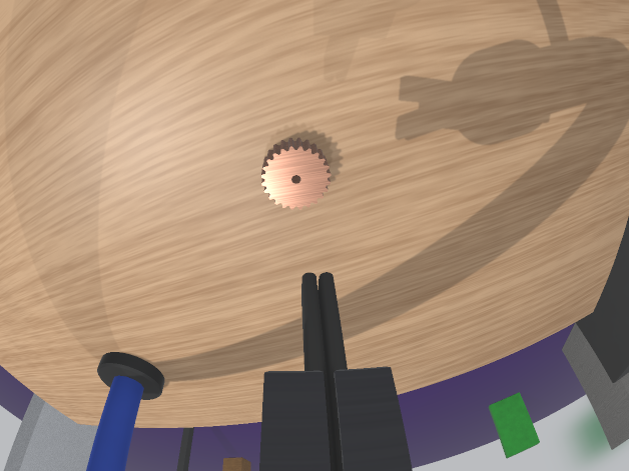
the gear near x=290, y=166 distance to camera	18.7 cm.
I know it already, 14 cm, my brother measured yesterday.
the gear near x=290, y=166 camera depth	14 cm.
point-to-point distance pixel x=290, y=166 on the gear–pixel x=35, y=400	136 cm.
